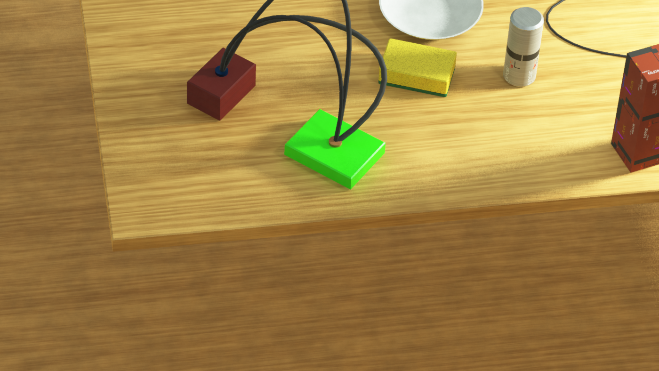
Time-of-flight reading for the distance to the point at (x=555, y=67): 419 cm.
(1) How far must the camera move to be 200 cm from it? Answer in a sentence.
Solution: It works out to 219 cm.
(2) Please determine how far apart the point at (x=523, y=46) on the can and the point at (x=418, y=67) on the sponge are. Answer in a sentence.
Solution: In the real scene, the point at (x=523, y=46) on the can and the point at (x=418, y=67) on the sponge are separated by 17 cm, point to point.
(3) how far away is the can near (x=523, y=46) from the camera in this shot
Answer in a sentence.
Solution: The can near (x=523, y=46) has a depth from the camera of 409 cm.
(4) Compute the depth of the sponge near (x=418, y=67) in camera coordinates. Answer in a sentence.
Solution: The camera sees the sponge near (x=418, y=67) at a depth of 412 cm.
